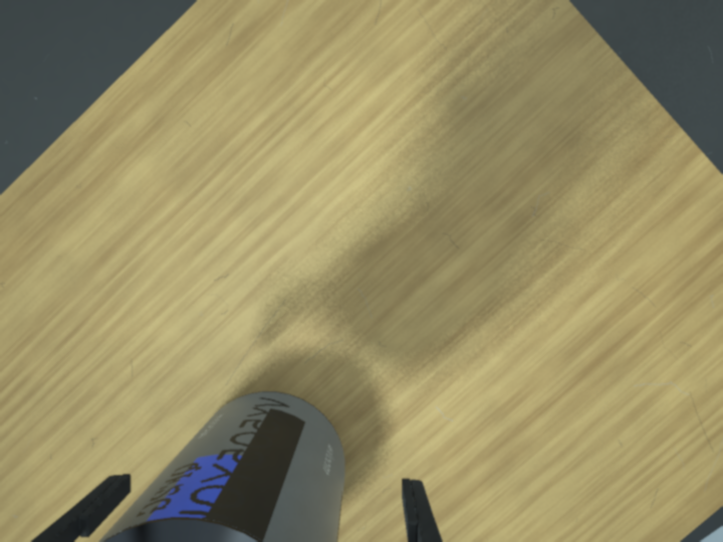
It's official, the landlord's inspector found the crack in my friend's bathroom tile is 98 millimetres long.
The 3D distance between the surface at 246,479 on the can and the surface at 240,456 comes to 14 millimetres.
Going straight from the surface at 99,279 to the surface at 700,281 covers 291 millimetres.
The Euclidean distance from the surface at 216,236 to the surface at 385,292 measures 86 millimetres.
